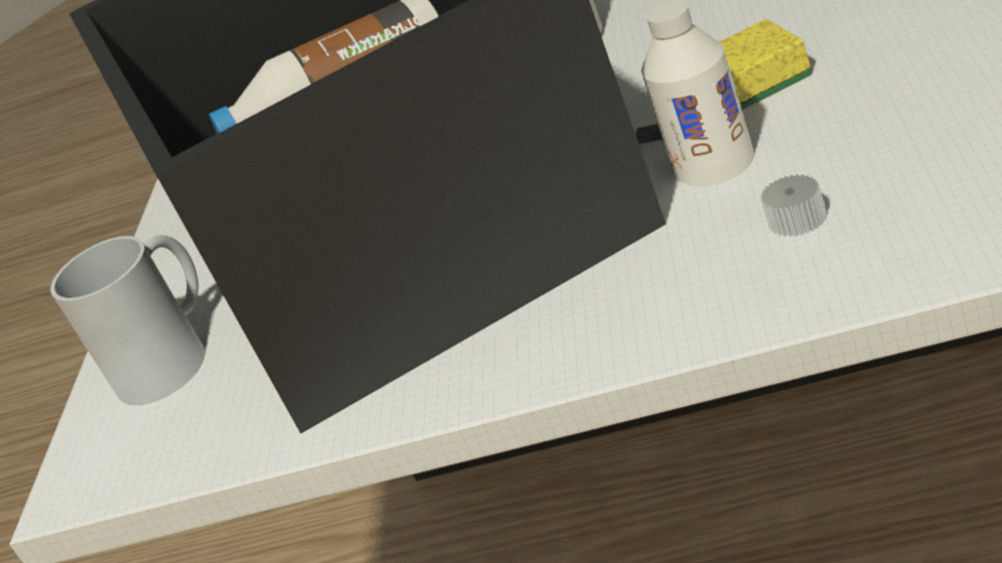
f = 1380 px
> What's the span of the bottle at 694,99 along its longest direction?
My estimate is 13.9 cm.
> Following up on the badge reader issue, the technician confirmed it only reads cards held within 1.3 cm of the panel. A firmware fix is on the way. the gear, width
That'd be about 3.8 cm.
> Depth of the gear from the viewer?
Roughly 91.8 cm from the viewpoint.
